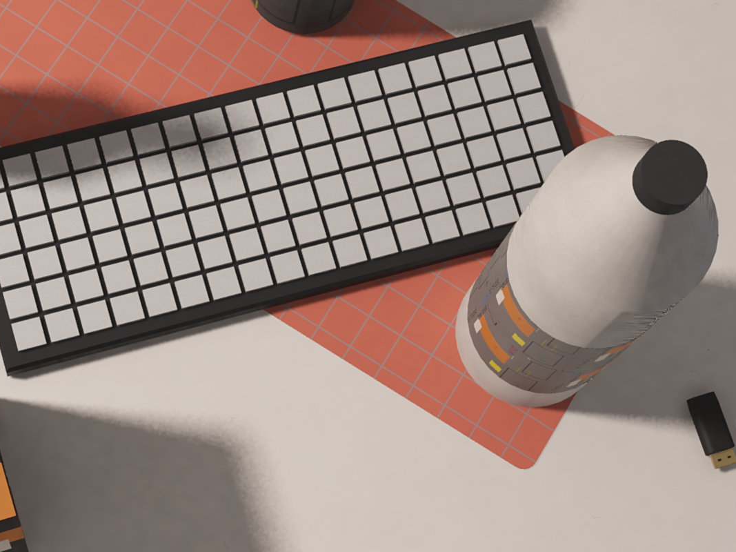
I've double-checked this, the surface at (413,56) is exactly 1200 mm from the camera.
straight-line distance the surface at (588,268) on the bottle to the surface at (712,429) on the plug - 274 mm
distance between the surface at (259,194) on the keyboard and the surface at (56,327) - 142 mm
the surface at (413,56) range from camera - 1200 mm
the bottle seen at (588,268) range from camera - 930 mm
